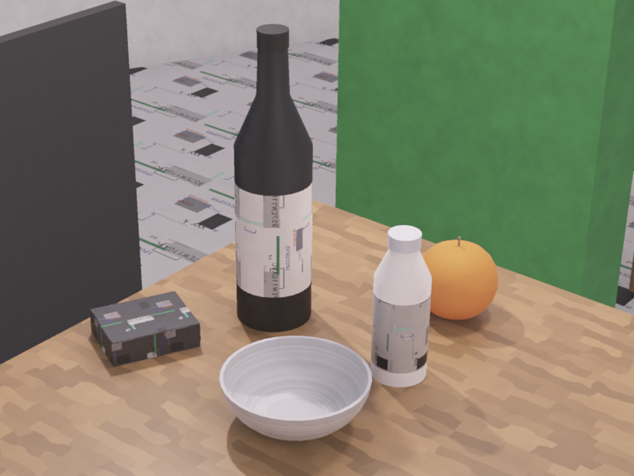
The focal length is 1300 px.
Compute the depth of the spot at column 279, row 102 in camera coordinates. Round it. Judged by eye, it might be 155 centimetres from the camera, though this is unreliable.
120 centimetres
